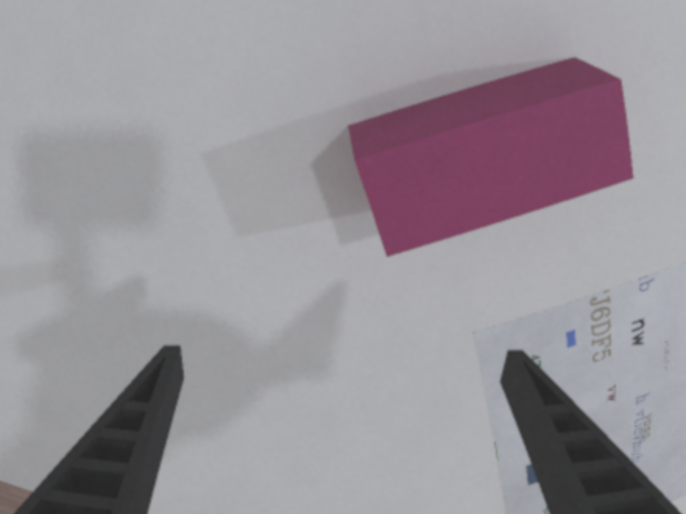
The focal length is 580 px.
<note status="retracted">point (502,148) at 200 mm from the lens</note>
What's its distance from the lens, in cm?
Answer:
17.5
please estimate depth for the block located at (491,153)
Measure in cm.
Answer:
17.5
